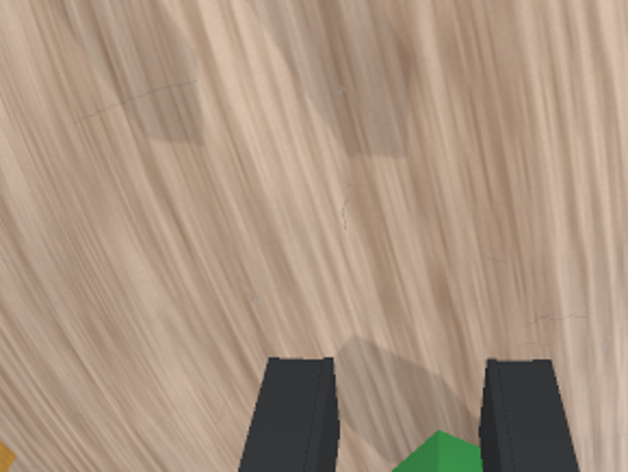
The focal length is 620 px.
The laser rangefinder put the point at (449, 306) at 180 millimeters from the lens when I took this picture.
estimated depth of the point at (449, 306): 180 millimeters
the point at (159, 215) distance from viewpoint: 181 millimeters
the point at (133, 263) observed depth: 193 millimeters
